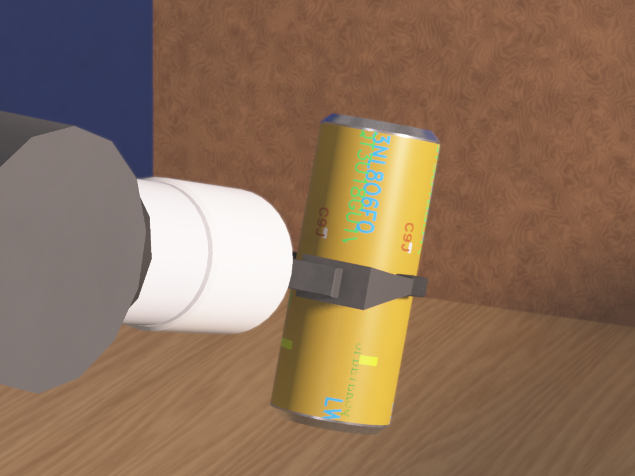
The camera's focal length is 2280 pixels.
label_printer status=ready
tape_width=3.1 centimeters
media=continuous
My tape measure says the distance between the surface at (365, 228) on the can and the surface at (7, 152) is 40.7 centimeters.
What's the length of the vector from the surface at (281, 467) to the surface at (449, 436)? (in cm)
21.1 centimeters.
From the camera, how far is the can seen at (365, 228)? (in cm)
132.8 centimeters.
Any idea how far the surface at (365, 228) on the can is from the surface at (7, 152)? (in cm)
40.7 centimeters.
